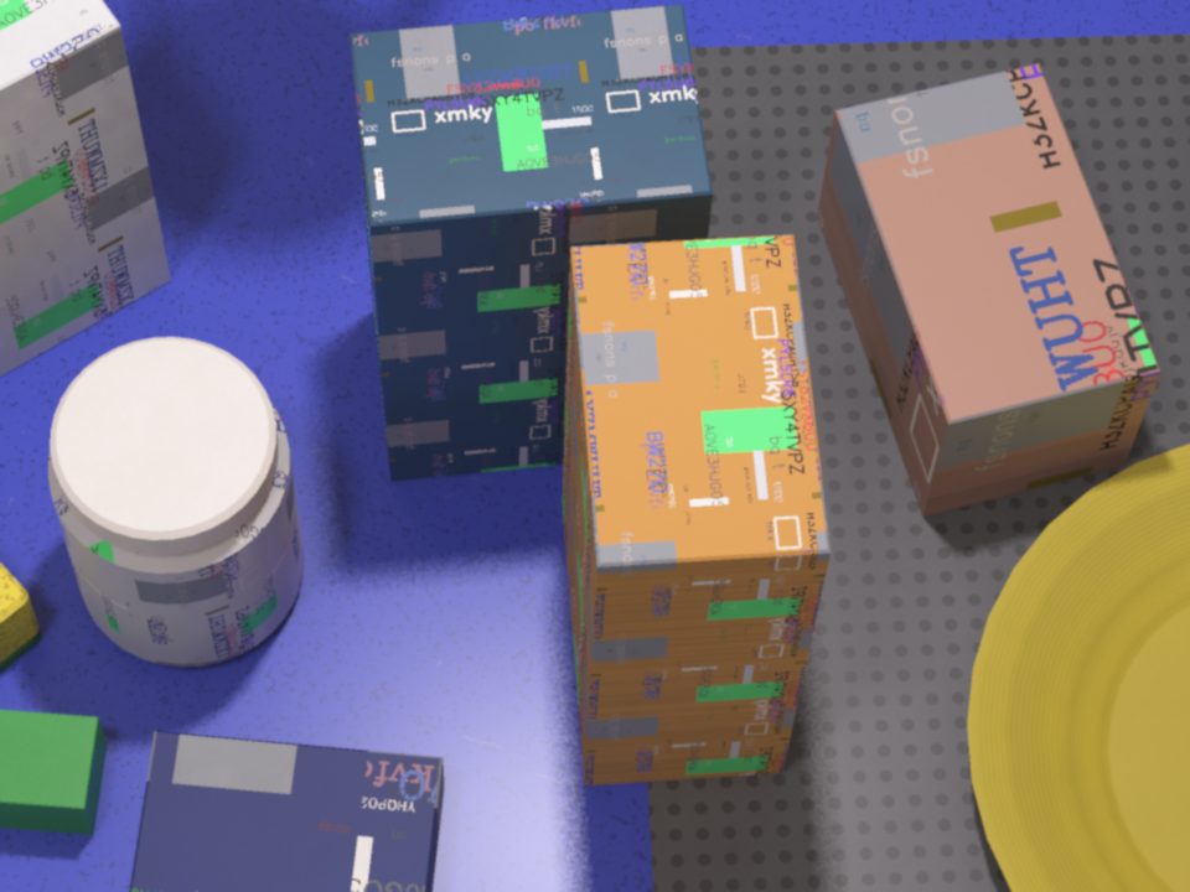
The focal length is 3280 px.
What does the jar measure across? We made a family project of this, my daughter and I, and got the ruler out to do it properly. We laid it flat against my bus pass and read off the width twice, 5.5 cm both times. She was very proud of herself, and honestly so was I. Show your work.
Distance: about 98.0 cm
Opposite edges: (59, 521), (293, 482)
Size in the image = sqrt((293 - 59)^2 + (521 - 482)^2) = 237 px
Real size = distance * size in the image / focal length = 98.0 * 237 / 3280 = 7.1 cm
